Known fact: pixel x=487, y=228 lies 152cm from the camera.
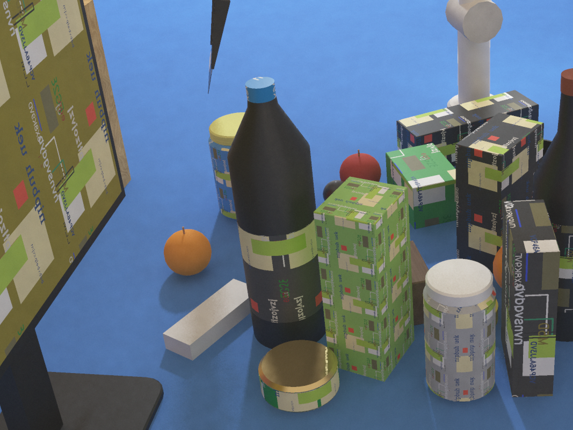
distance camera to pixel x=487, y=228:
152cm
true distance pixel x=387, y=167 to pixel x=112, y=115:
55.6cm
